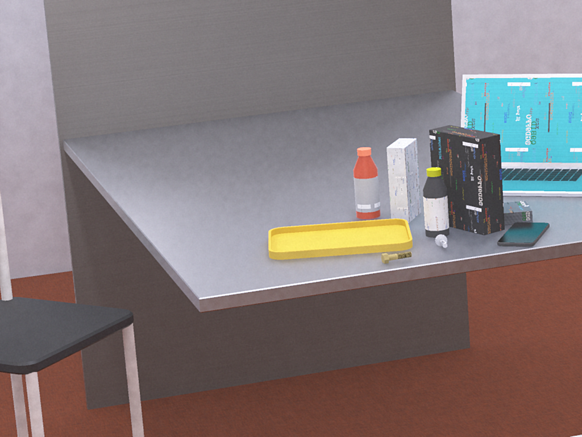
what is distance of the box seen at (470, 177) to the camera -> 4.09 m
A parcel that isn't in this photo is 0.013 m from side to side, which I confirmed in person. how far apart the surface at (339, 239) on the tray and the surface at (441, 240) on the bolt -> 0.24 m
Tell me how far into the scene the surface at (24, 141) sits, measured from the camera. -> 6.87 m
